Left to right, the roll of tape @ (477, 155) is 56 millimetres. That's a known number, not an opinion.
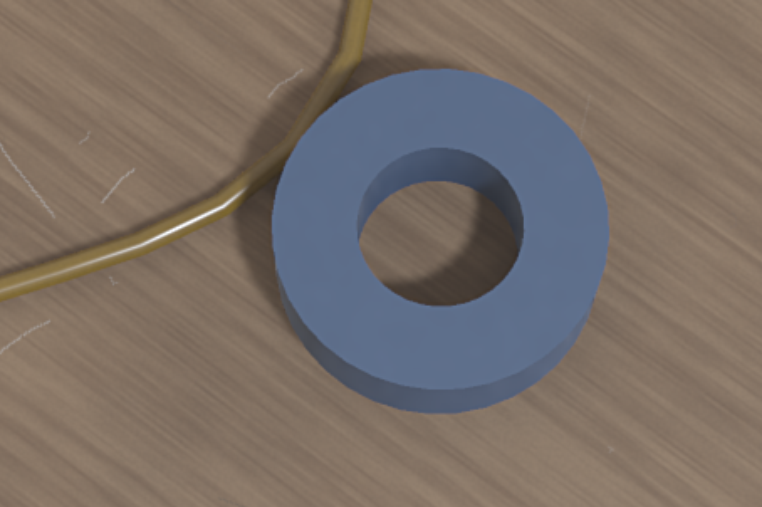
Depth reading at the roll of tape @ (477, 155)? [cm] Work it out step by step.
Physical span = 5.6 cm (as stated)
Edge pixels: (272, 241), (608, 241)
Span in pixels = 608 - 272 = 336 px
Focal length: about 2330 px
Distance from the camera = focal length * physical span / span in pixels = 2330 * 5.6 / 336 = 38.8 cm
